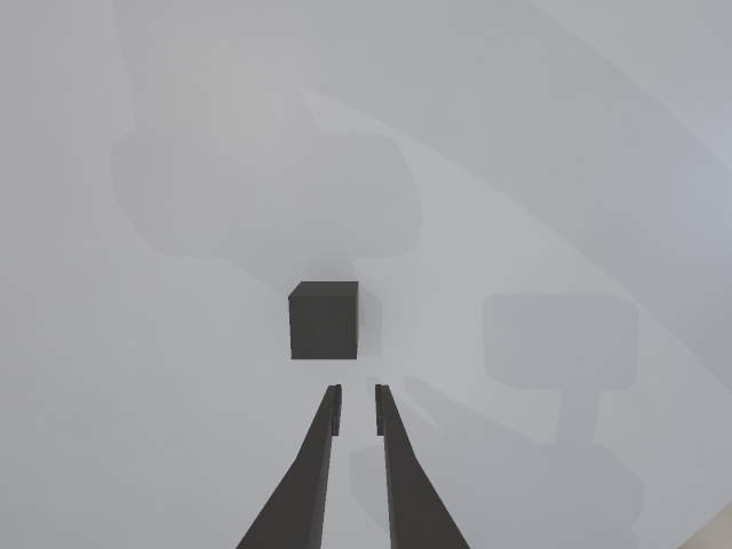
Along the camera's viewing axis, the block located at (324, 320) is 14.9 cm out.
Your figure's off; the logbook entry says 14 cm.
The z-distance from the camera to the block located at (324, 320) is 14 cm.
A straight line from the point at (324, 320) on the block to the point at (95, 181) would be 12 cm long.
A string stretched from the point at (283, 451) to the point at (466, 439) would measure 9.4 cm.
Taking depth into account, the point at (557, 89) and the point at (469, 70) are 3.7 cm apart.
